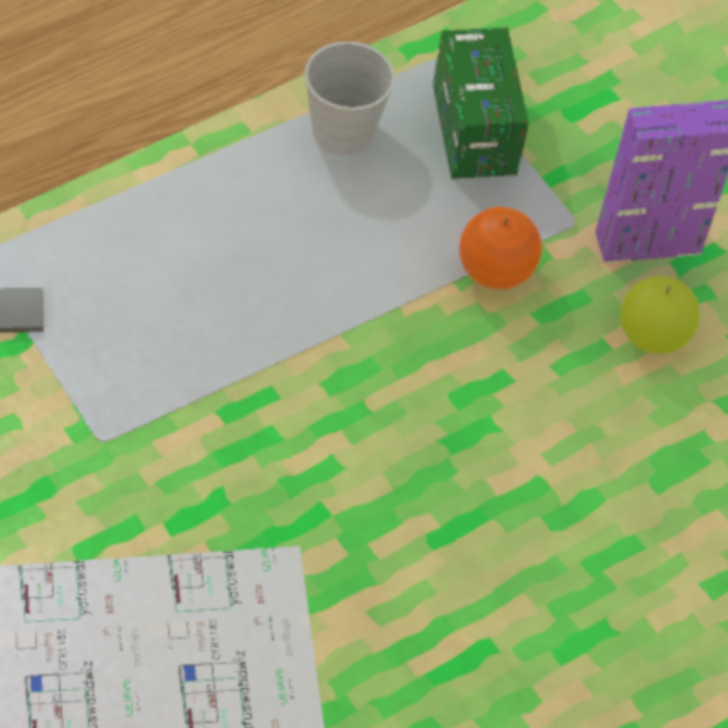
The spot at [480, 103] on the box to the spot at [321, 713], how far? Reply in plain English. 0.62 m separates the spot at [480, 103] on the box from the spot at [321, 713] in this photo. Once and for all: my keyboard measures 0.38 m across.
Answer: I'll go with the given 0.62 m.
